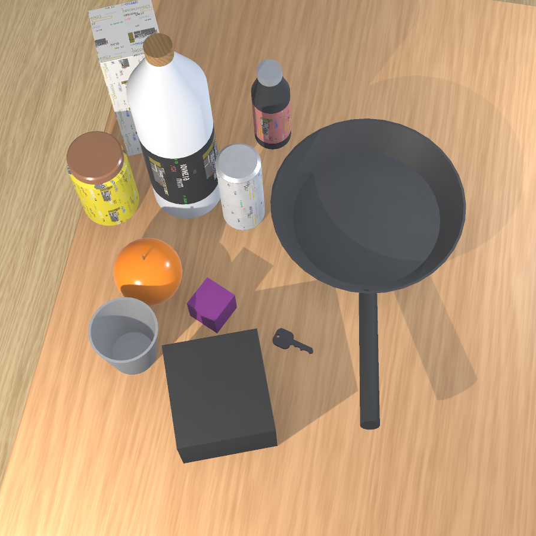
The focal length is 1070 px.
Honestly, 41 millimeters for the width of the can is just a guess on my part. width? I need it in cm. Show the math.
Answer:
Distance from the camera ≈ 125.5 cm
Edges: (219, 189), (262, 183)
Size in the image = √((262 - 219)² + (189 - 183)²) = 43 px
True size = distance from the camera · size in the image / focal length = 125.5 · 43 / 1070 = 5.0 cm
